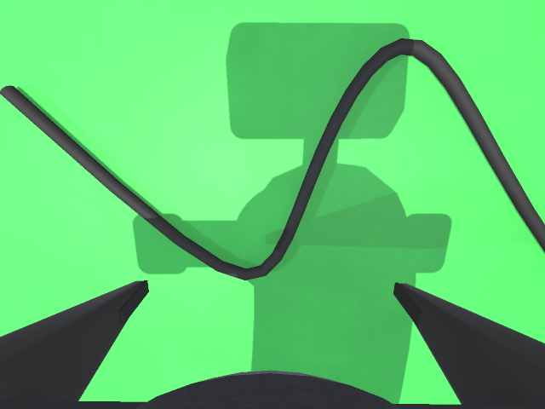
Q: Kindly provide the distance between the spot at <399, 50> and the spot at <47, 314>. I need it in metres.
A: 0.219 meters
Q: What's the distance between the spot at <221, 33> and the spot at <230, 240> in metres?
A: 0.094 meters
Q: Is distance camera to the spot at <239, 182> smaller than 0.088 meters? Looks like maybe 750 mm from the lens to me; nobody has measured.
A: no
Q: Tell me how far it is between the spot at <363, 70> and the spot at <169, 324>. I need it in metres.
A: 0.161 meters
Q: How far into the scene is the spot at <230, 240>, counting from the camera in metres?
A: 0.135 meters
